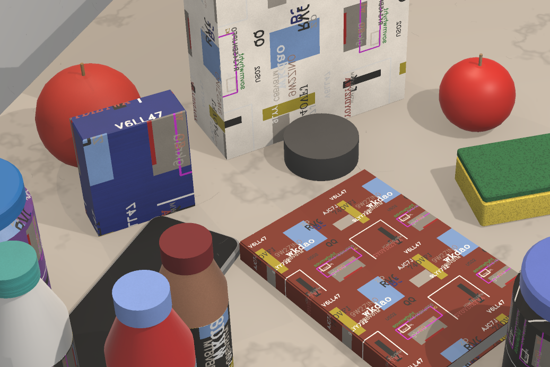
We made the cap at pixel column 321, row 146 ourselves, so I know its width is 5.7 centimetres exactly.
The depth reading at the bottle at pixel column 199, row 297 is 67.2 centimetres.
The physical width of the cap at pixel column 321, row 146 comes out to 5.7 centimetres.
